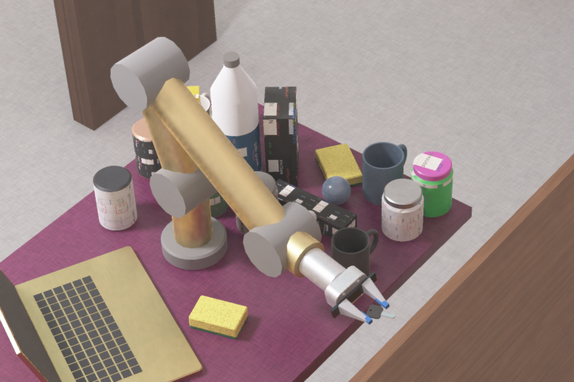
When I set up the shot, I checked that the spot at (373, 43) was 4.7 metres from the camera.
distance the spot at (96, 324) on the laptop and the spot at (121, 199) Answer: 0.26 metres
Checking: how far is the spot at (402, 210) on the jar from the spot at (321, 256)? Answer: 0.26 metres
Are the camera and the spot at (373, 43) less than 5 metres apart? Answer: yes
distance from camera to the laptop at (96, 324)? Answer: 2.58 metres
